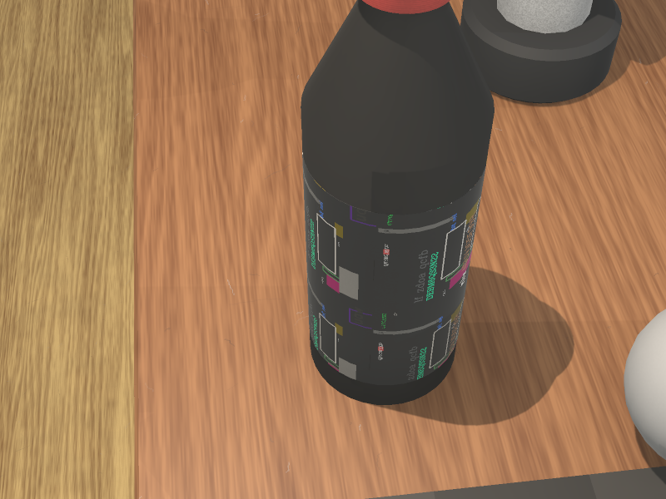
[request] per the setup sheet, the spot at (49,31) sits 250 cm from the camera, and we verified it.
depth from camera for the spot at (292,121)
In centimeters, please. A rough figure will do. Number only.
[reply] 61
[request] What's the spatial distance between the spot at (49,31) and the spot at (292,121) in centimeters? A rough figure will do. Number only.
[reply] 208
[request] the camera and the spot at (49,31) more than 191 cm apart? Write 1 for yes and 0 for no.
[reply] 1
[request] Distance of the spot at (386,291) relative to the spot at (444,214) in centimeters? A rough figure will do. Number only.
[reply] 5
